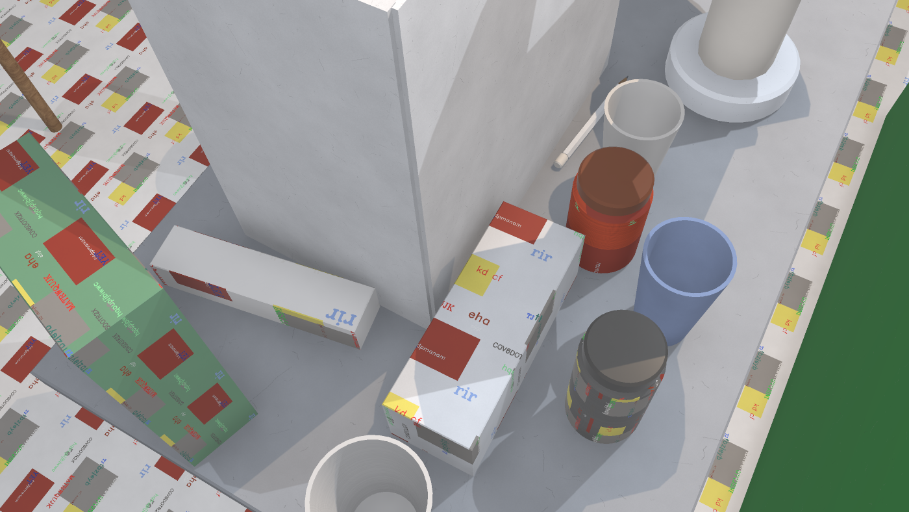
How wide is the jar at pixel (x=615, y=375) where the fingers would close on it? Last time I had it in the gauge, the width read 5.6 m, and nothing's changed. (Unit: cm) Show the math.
5.6 m can't be right, so I'll go by the picture.
Distance ≈ 53.2 cm
Edges: (576, 357), (653, 396)
Size in the image = √((653 - 576)² + (396 - 357)²) = 86 px
Focal length ≈ 790 px
Real size = distance · size in the image / focal length = 53.2 · 86 / 790 = 5.8 cm
